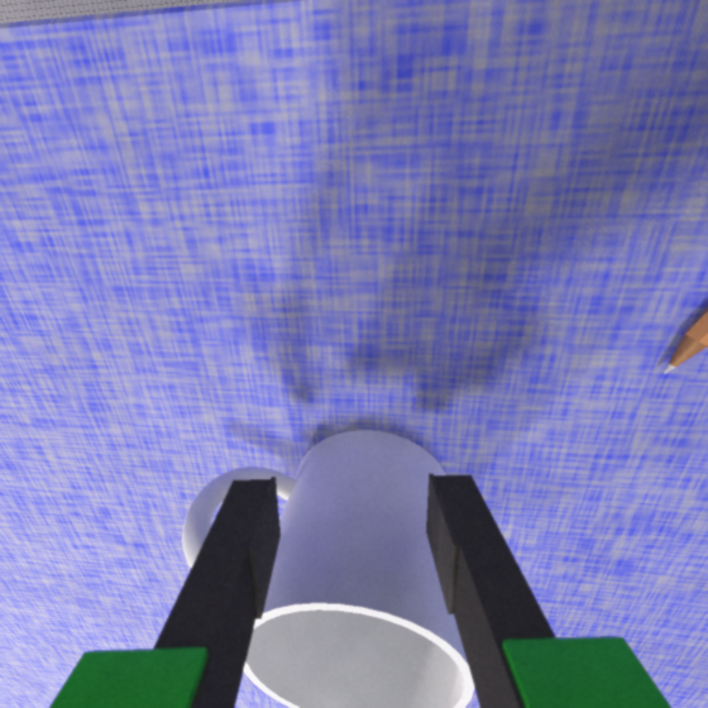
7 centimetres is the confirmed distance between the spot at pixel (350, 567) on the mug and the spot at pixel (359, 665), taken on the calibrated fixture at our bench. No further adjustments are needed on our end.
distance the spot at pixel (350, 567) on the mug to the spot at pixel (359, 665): 7 centimetres
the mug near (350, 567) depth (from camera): 11 centimetres
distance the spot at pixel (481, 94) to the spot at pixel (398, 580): 14 centimetres
